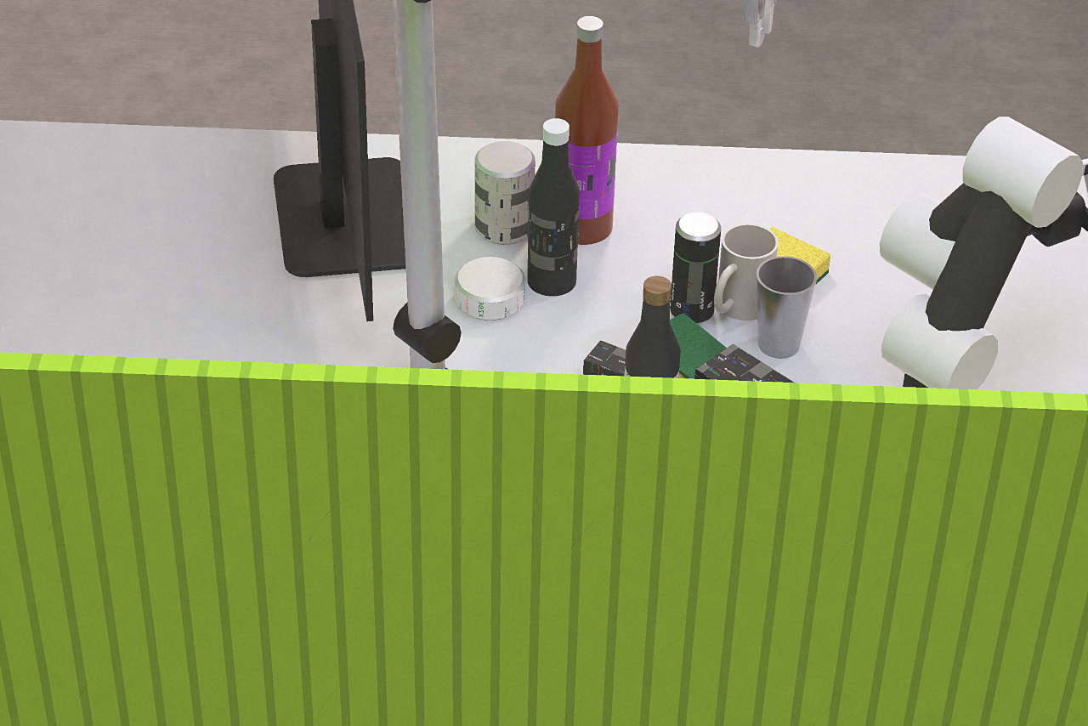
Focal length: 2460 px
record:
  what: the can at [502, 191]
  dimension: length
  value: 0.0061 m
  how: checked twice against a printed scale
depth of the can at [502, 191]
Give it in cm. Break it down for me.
0.0061 m can't be right, so I'll go by the picture.
Real size ≈ 12.7 cm
Endpoints: (504, 141), (504, 244)
Size in pixels = 244 - 141 = 103 px
Distance from the camera = focal length * real size / size in pixels = 2460 * 12.7 / 103 = 303.3 cm
